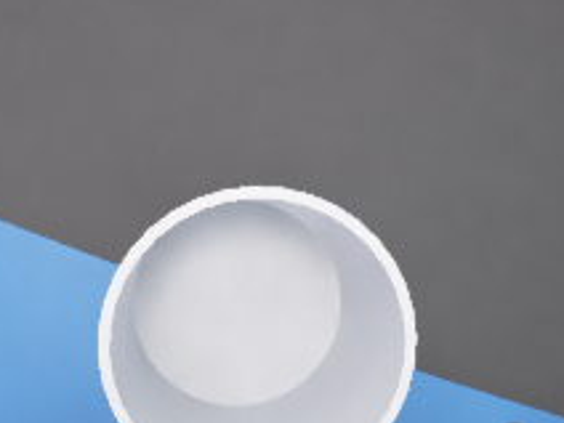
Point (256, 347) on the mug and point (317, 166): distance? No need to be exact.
around 7 cm

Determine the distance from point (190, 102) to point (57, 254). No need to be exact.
around 8 cm

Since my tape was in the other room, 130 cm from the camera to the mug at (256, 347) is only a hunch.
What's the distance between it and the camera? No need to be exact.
around 30 cm

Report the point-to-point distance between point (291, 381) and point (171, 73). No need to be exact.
around 13 cm

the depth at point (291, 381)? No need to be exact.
around 30 cm

